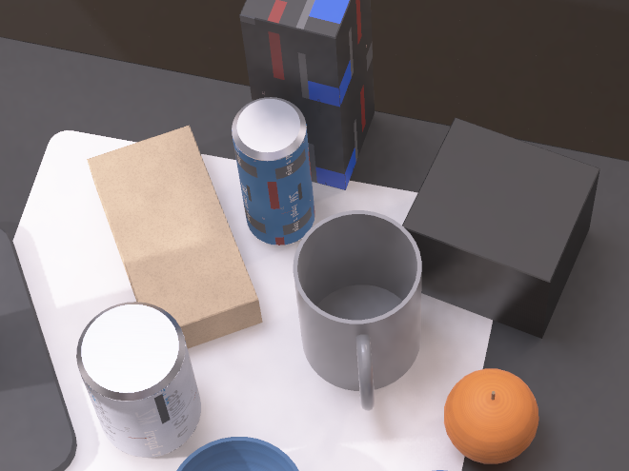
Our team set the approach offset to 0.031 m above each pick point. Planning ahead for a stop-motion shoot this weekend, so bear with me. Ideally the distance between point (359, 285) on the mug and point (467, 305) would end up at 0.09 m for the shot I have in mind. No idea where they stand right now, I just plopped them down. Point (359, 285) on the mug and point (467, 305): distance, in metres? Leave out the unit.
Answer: 0.08
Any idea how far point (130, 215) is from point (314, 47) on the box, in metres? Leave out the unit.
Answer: 0.21
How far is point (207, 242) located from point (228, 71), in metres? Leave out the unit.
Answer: 0.67
